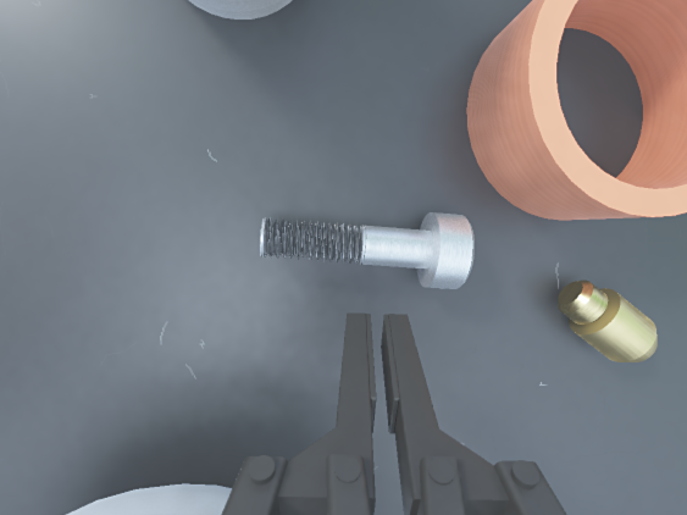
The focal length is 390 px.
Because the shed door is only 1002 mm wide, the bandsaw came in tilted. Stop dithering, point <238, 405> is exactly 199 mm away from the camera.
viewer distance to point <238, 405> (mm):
199
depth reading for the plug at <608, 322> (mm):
187
